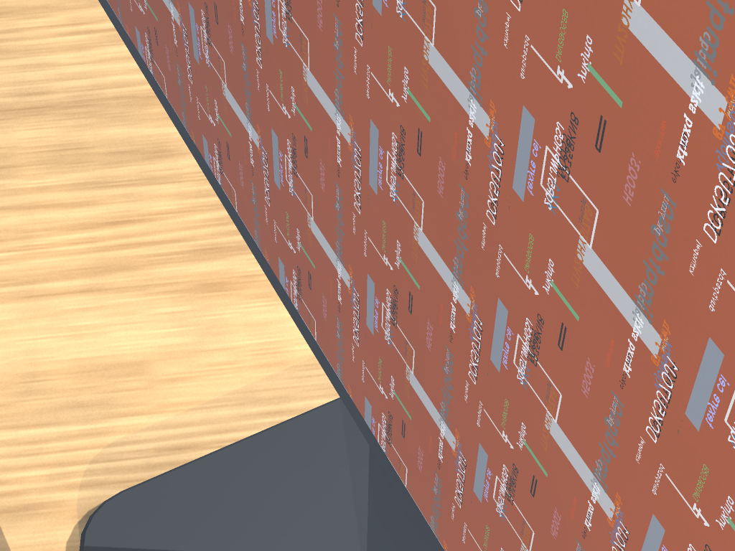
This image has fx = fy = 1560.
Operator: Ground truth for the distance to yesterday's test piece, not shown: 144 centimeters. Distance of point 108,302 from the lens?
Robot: It's about 67.5 centimeters away.
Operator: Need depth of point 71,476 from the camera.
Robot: Looks like 62.2 centimeters.
